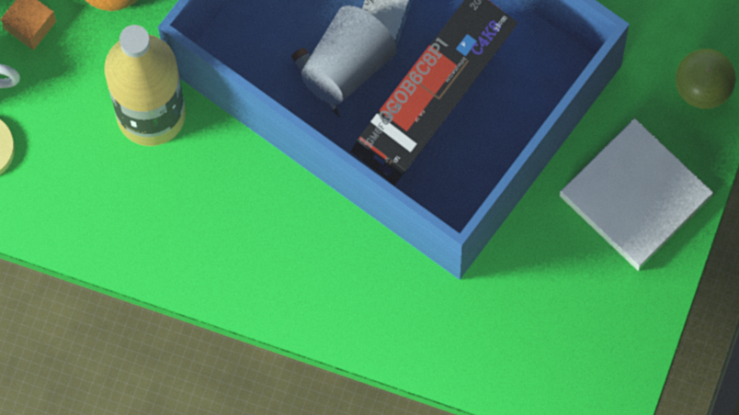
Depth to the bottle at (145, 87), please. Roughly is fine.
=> around 15 feet
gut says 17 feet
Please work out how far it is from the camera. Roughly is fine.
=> around 15 feet
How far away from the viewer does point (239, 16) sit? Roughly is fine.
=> around 16 feet
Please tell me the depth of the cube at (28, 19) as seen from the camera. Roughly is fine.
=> around 16 feet
